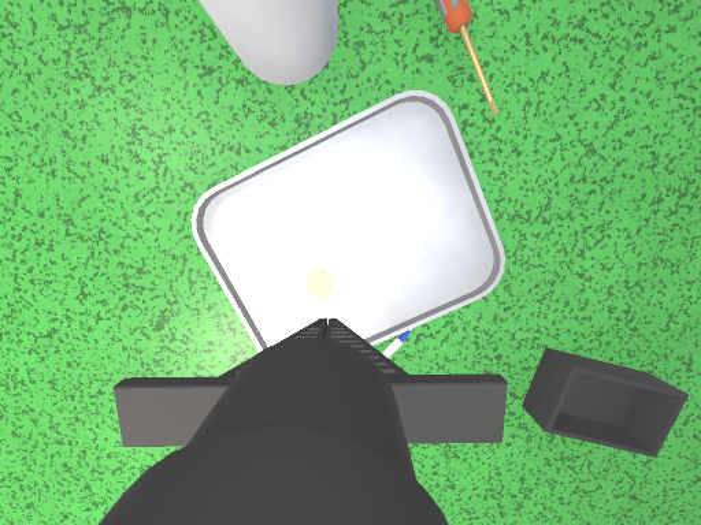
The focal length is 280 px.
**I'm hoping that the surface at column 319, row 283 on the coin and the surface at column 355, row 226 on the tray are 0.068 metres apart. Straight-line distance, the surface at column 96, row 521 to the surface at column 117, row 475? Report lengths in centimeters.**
~6 cm

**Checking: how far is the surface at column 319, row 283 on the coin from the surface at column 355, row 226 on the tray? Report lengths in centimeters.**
~5.4 cm

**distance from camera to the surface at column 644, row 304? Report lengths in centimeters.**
~23.5 cm

